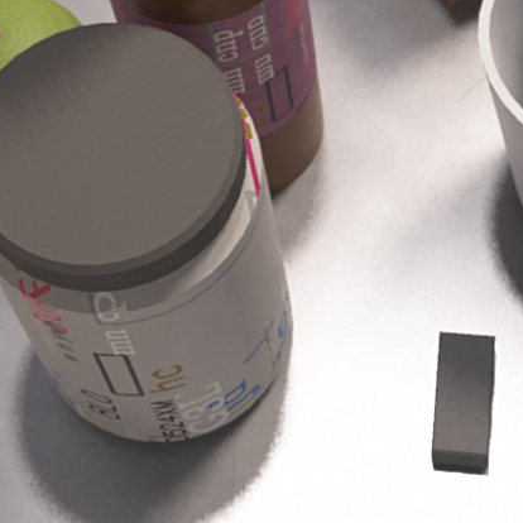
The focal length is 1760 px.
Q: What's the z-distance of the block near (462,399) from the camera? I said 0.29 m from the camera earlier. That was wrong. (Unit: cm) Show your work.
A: True span ≈ 4.1 cm
Edge pixels: (458, 464), (467, 333)
Apparent span = √((467 - 458)² + (464 - 333)²) = 131 px
Depth = focal length × true span / apparent span = 1760 × 4.1 / 131 = 55.1 cm
